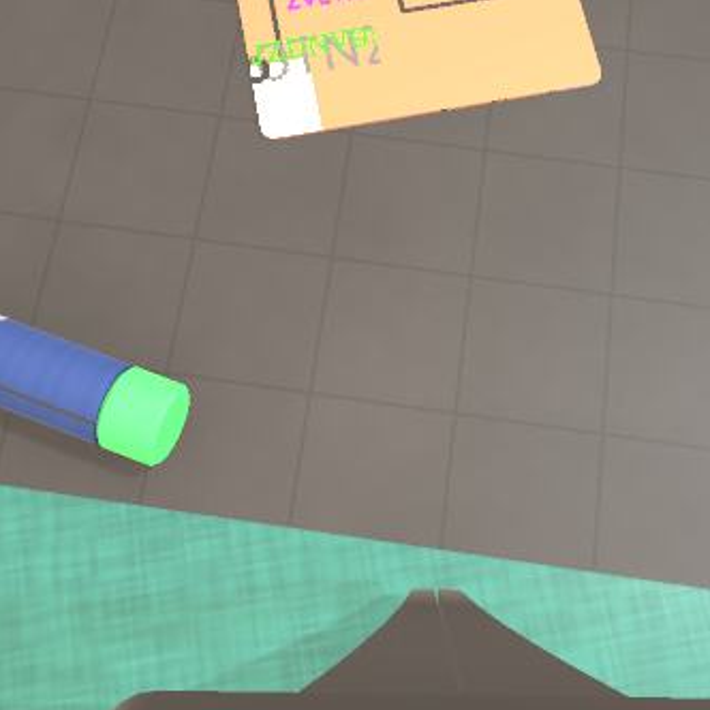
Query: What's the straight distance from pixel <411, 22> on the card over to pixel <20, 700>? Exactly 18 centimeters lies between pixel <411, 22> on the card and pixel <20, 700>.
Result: 18 centimeters
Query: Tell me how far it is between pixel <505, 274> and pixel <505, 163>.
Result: 2.9 centimeters
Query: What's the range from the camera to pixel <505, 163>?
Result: 18.7 centimeters
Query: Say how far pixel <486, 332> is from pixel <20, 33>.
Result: 14 centimeters
